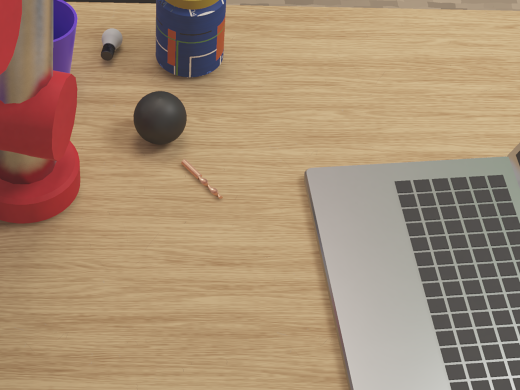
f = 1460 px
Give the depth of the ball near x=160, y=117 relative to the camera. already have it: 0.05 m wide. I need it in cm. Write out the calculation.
Real size ≈ 5.0 cm (given)
Opposite edges: (133, 117), (186, 117)
Apparent size = 186 - 133 = 53 px
Distance = focal length × real size / apparent size = 1460 × 5.0 / 53 = 137.7 cm
